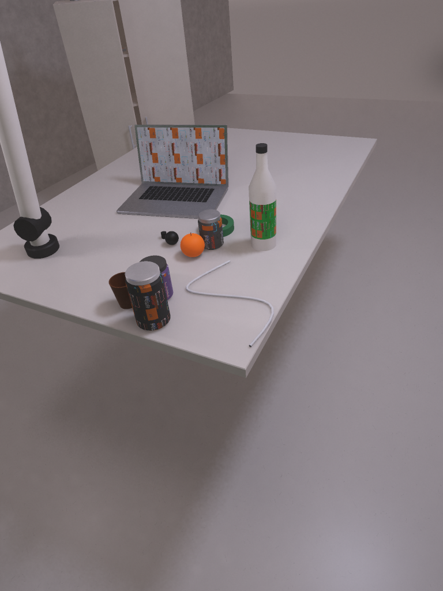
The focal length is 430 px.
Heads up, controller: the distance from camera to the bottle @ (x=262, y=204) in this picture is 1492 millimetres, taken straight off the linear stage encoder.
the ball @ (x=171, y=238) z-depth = 1663 millimetres
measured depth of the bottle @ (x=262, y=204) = 1492 millimetres
